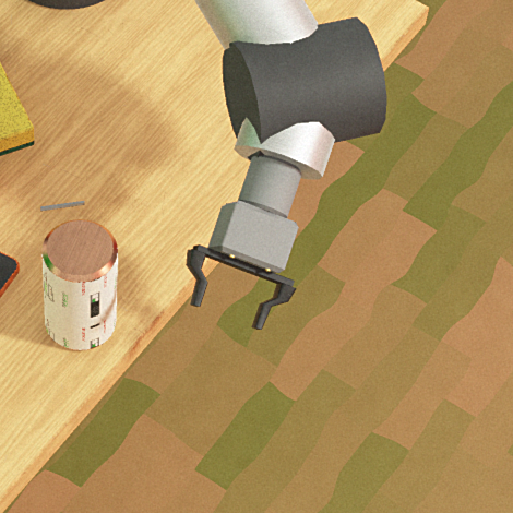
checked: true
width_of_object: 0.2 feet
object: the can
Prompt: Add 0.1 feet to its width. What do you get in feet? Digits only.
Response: 0.3

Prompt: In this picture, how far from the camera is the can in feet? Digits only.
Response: 4.6

